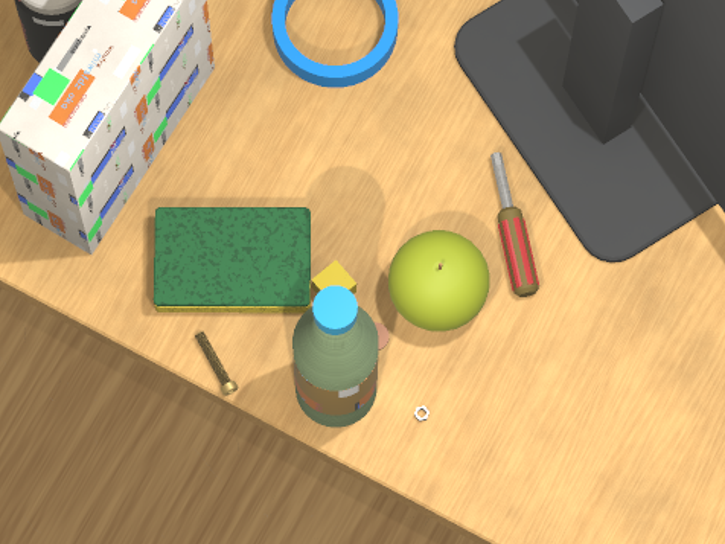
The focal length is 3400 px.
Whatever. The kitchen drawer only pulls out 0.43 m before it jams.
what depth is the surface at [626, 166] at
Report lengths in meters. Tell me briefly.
Roughly 2.53 m from the viewpoint.
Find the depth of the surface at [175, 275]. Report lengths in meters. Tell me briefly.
It's 2.49 m away.
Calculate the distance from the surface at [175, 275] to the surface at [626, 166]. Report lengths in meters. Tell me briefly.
It's about 0.35 m.
